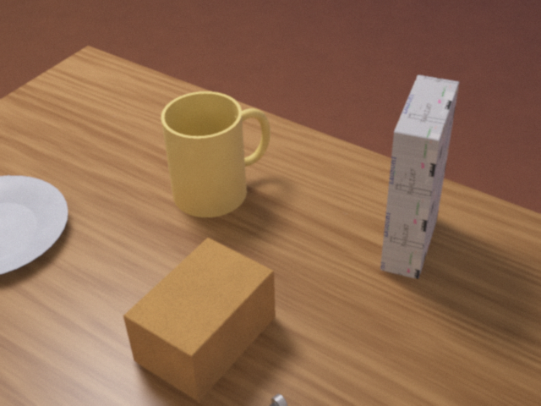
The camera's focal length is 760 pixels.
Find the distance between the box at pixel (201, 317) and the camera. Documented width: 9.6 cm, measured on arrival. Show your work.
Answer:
Real size ≈ 9.6 cm (as stated)
Edges: (150, 370), (250, 258)
Size in the image = √((250 − 150)² + (370 − 258)²) = 150 px
Distance from the camera = focal length × real size / size in the image = 760 × 9.6 / 150 = 48.6 cm
